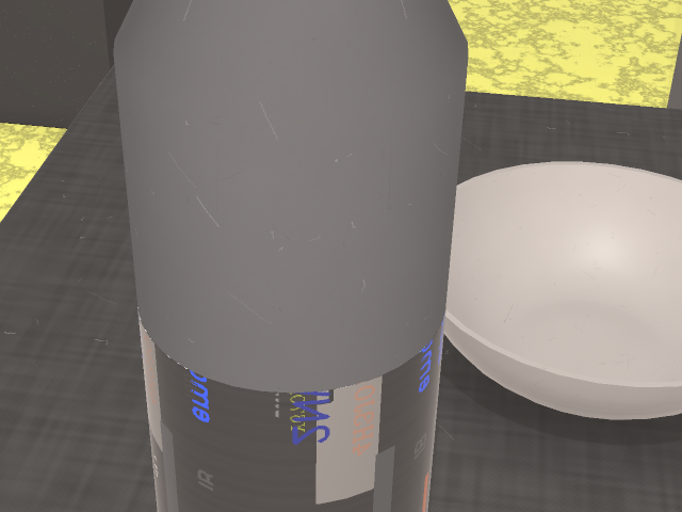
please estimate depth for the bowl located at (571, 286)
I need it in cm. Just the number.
59.6
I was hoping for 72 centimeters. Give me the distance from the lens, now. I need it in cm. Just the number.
59.6
